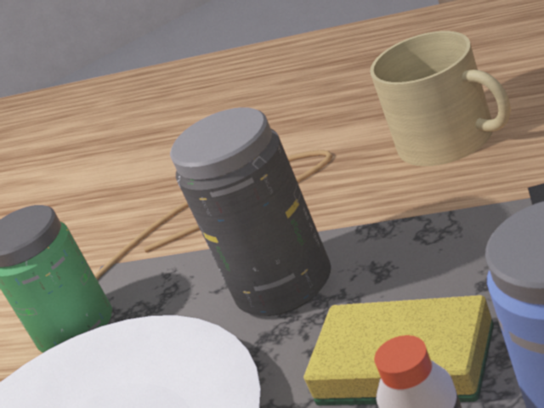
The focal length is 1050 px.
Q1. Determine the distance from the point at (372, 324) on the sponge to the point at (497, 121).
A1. roughly 0.249 m

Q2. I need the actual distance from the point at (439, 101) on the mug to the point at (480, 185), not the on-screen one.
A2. roughly 0.079 m

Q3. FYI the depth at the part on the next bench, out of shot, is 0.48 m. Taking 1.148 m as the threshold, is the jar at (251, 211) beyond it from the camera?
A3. no

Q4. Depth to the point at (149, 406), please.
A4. roughly 0.767 m

